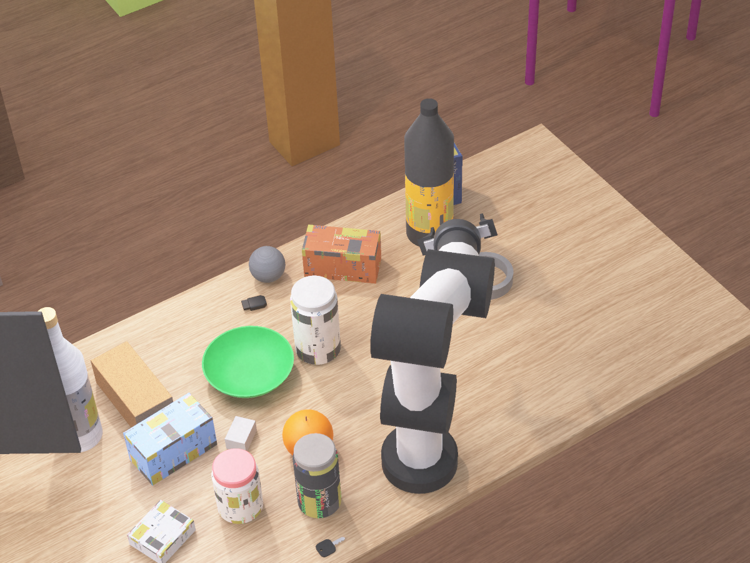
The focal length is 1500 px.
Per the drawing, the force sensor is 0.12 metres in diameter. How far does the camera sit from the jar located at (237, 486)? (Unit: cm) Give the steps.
True size ≈ 7.1 cm
Opposite edges: (214, 489), (260, 482)
Size in the image = √((260 − 214)² + (489 − 482)²) = 47 px
Distance = focal length × true size ÷ size in the image = 1500 × 7.1 ÷ 47 = 226.6 cm
